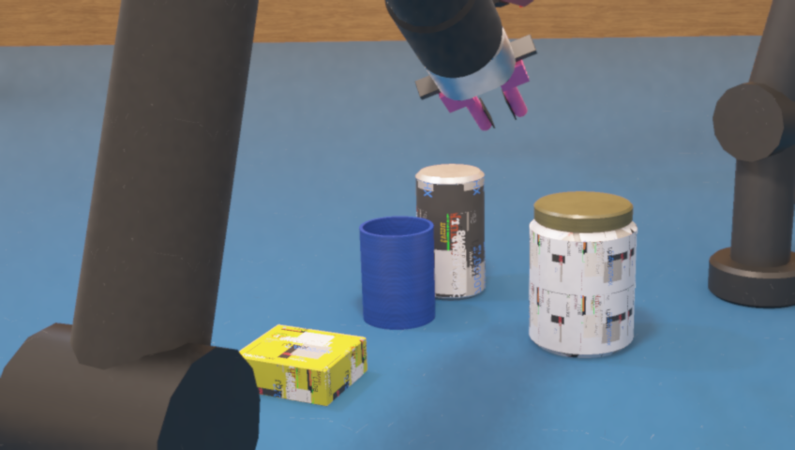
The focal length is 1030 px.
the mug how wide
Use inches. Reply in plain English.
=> Probably around 2.6 inches.
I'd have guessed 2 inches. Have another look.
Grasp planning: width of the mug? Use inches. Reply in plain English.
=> I'd estimate 2.6 inches.
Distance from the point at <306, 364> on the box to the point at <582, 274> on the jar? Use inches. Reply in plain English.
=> approx 9.2 inches
